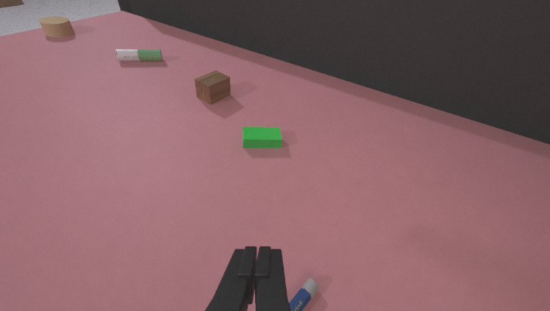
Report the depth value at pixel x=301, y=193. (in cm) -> 24.4 centimetres.
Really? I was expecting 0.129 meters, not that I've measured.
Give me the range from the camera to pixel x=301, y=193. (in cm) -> 24.4 centimetres.
